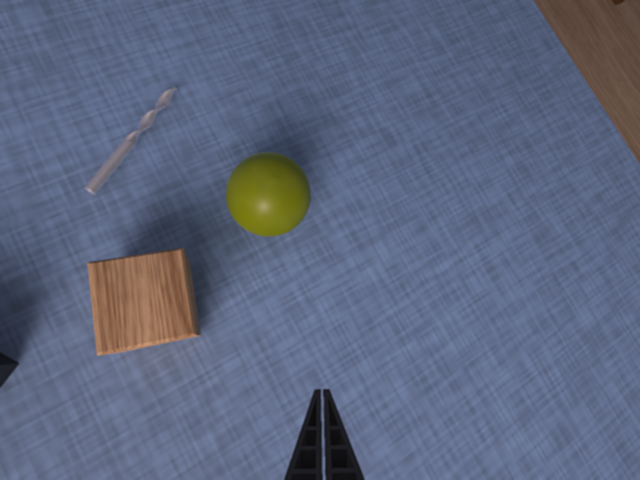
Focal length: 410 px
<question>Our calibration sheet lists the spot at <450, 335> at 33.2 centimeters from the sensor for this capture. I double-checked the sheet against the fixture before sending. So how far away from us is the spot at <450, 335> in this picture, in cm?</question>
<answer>According to the information above, 33.2 centimeters.</answer>
